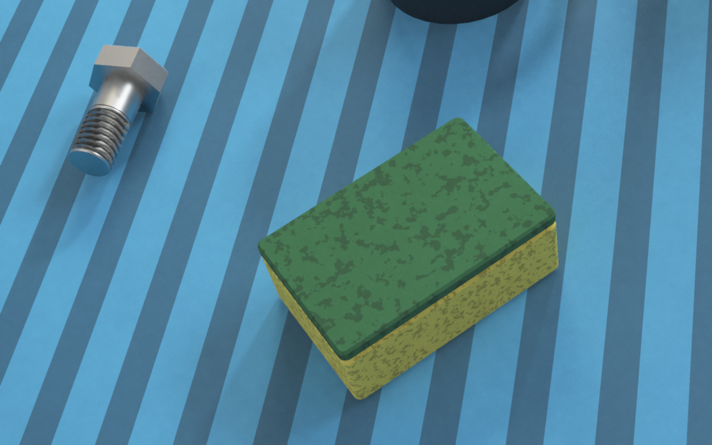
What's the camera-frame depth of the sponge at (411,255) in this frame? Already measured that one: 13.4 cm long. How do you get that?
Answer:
Real size = 13.4 cm, as given
Edges: (302, 326), (522, 177)
Size in the image = sqrt((522 - 302)^2 + (326 - 177)^2) = 266 px
Focal length: about 1170 px
Depth = focal length * real size / size in the image = 1170 * 13.4 / 266 = 58.9 cm
